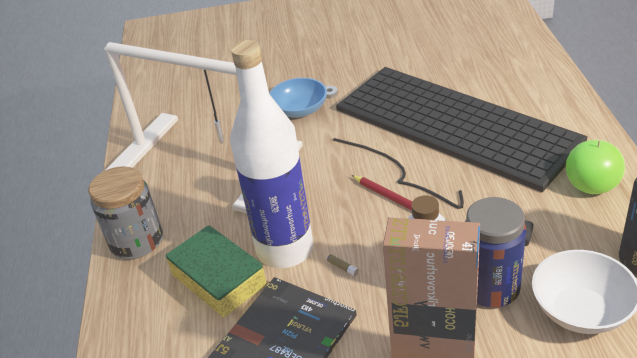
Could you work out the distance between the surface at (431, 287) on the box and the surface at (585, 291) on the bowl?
0.259 metres
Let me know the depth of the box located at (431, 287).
0.716 metres
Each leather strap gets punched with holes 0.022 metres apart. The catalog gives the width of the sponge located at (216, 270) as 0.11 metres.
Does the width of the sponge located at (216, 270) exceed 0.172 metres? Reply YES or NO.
NO
